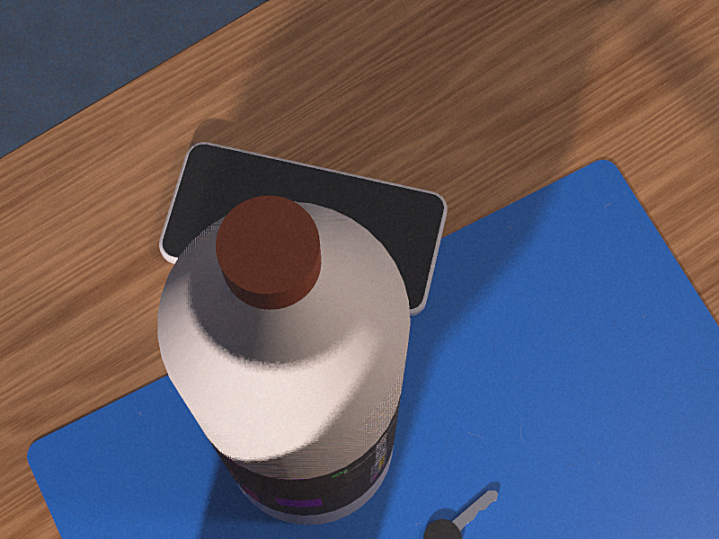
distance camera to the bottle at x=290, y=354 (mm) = 386
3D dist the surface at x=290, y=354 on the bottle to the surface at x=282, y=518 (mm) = 264
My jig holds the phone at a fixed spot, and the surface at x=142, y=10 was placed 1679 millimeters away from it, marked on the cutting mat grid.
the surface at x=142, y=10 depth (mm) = 1679
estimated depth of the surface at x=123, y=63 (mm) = 1654
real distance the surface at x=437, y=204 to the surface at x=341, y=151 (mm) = 65
